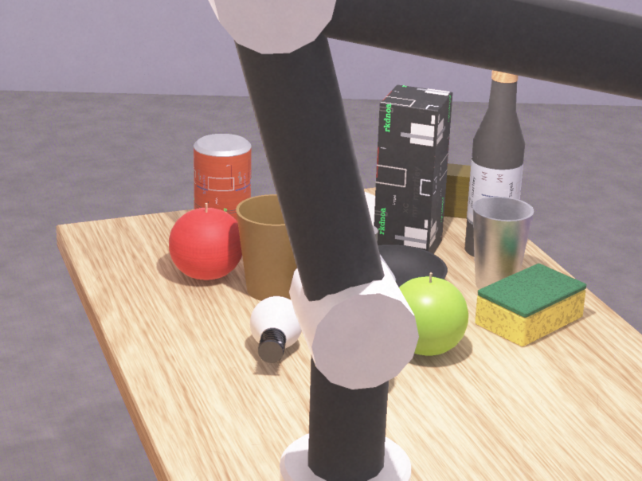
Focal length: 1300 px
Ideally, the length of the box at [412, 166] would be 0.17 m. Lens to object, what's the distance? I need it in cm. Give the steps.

True size ≈ 18.2 cm
Edges: (405, 246), (416, 87)
Apparent size = √((416 − 405)² + (246 − 87)²) = 159 px
Distance from the camera = focal length × true size ÷ apparent size = 1300 × 18.2 ÷ 159 = 148.8 cm
